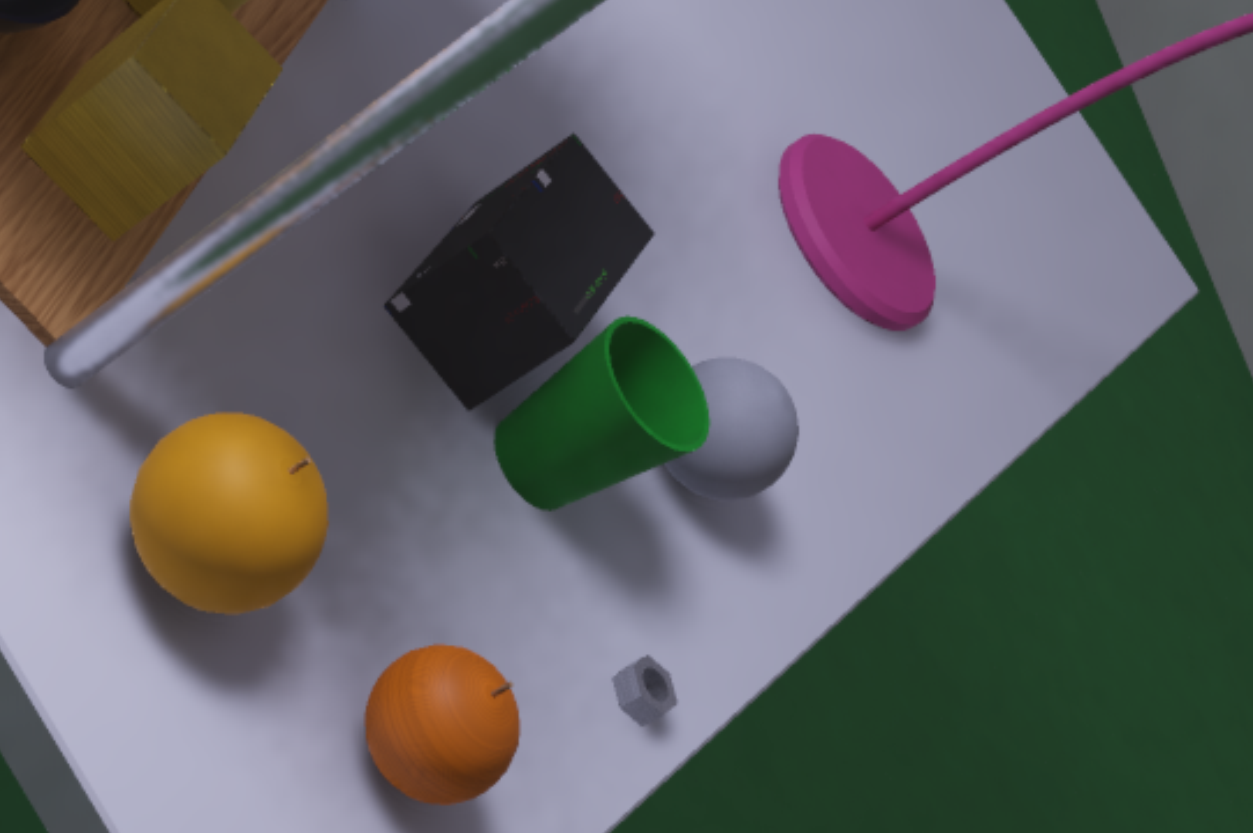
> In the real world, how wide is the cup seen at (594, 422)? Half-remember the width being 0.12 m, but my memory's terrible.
Approx. 0.06 m
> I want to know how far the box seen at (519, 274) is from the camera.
Approx. 1.35 m
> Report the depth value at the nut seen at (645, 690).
Approx. 1.35 m
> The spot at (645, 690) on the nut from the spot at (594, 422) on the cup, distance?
Approx. 0.12 m
